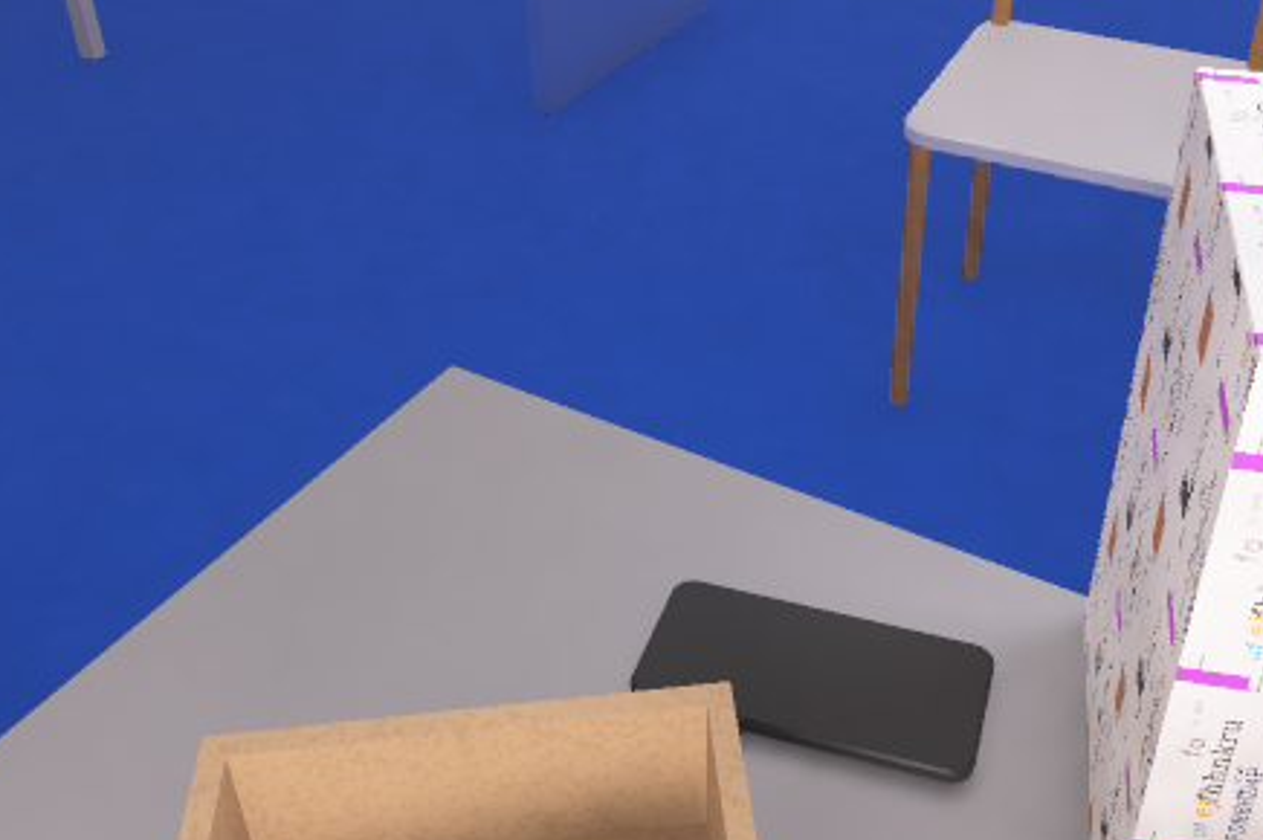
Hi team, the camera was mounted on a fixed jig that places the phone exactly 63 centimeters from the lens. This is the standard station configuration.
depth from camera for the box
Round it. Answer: 39 centimeters.
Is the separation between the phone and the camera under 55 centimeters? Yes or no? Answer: No.
